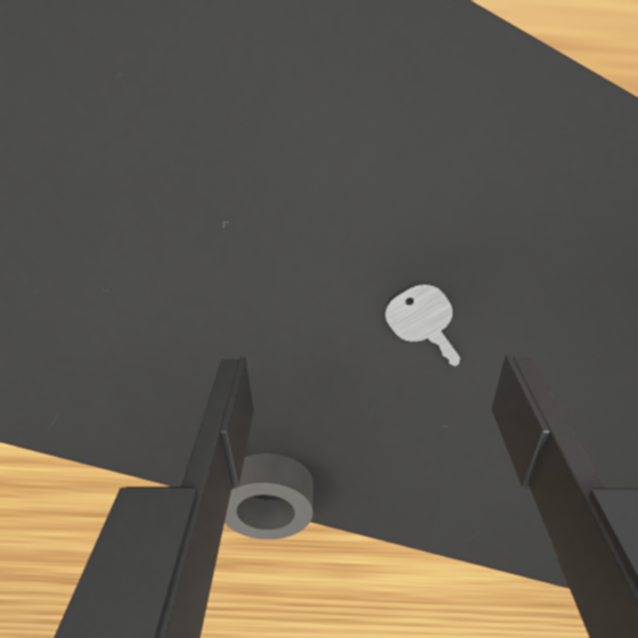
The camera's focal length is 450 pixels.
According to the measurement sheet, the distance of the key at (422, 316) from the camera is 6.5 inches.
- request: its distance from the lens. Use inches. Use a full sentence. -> The key at (422, 316) has a depth from the camera of 6.5 inches.
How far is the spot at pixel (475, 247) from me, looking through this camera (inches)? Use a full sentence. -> Measured from the camera, the spot at pixel (475, 247) is 6 inches away.
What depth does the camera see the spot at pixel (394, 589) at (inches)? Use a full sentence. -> Relative to the camera, the spot at pixel (394, 589) sits at a depth of 11 inches.
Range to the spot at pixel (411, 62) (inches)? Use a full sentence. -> The z-distance from the camera to the spot at pixel (411, 62) is 4.9 inches.
